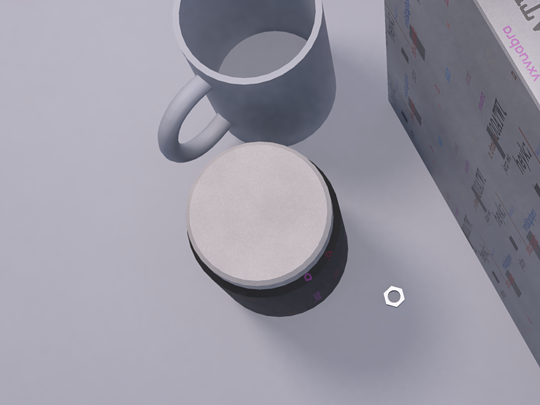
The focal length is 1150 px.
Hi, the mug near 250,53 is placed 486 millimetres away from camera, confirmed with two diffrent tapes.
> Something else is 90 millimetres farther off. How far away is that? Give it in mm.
576
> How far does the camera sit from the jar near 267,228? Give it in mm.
392
